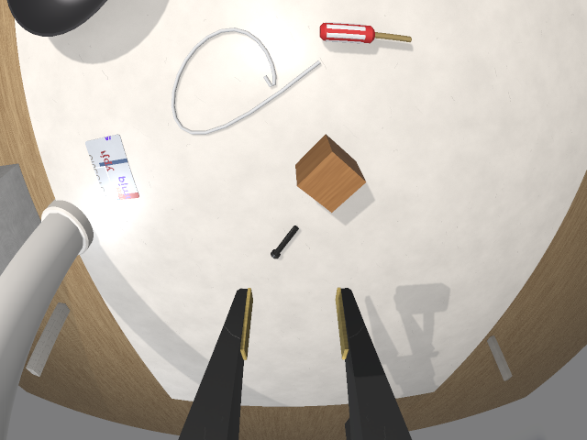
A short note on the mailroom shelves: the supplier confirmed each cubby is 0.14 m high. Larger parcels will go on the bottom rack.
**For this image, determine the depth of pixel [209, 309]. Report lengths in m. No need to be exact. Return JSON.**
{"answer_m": 0.47}

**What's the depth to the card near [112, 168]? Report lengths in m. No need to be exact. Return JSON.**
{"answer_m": 0.32}

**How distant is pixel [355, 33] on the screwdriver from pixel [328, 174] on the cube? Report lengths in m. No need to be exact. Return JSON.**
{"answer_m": 0.14}

